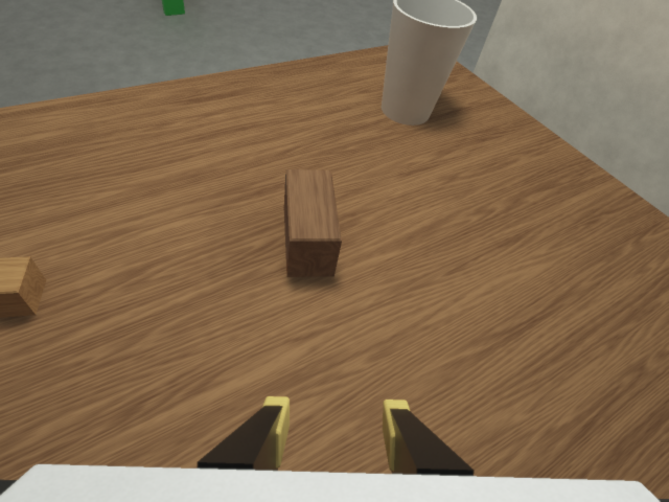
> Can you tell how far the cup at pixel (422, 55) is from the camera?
About 16.3in.
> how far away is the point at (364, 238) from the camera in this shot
About 14.3in.
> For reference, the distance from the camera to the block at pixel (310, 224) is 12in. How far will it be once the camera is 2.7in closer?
9.3in.
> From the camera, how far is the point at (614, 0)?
About 21.6in.
